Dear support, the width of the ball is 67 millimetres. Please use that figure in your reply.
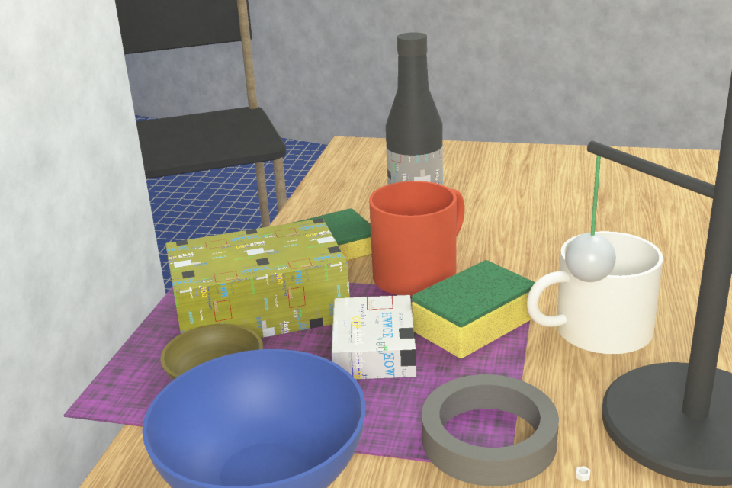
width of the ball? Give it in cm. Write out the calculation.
Real span = 6.7 cm (your figure)
No estimate is needed, so the answer is 6.7 cm.
